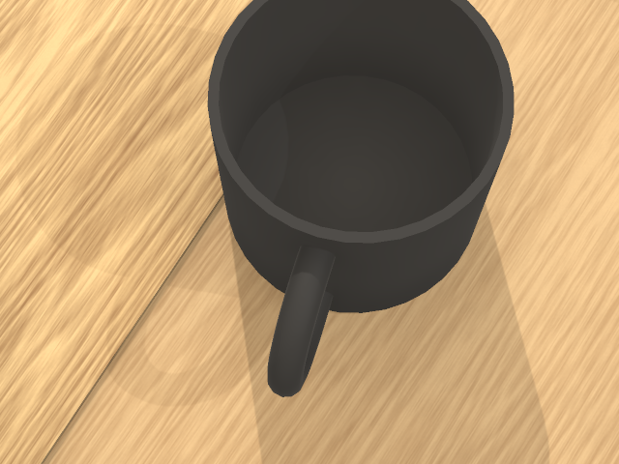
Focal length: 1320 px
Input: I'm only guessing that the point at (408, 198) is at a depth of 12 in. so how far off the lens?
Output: 16.6 in.
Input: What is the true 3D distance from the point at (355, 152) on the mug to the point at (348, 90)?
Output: 0.9 in.
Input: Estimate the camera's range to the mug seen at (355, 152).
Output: 16.8 in.
